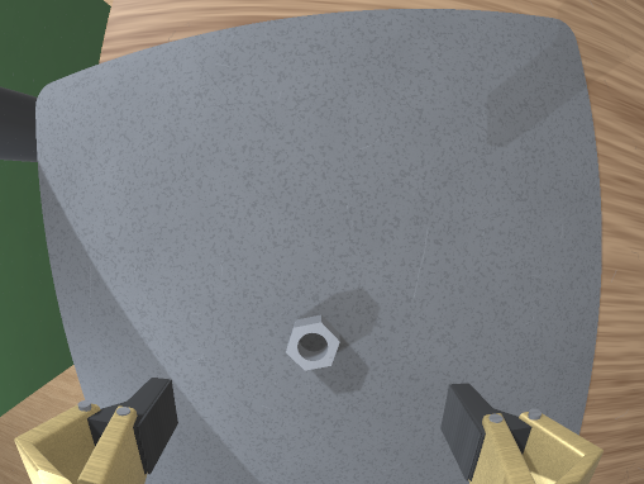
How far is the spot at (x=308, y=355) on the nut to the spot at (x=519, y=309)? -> 13 centimeters
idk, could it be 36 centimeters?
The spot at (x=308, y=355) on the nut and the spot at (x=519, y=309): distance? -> approx 13 centimeters
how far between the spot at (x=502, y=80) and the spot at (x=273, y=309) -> I'd say 19 centimeters.
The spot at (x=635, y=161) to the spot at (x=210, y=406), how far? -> Looks like 33 centimeters.
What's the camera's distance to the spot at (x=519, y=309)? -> About 21 centimeters.
